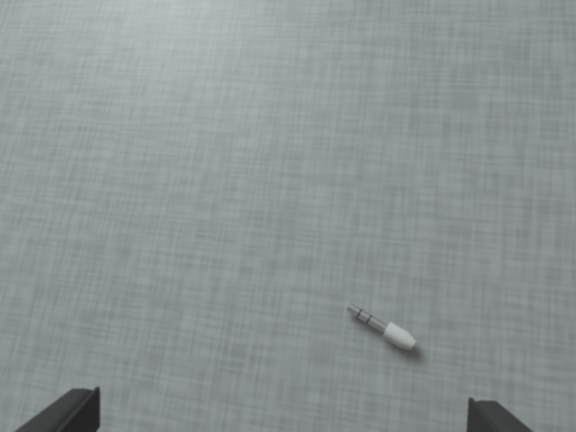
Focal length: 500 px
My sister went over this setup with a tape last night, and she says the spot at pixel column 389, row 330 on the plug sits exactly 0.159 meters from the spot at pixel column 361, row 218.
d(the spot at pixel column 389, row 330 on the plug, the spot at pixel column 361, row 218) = 0.159 meters
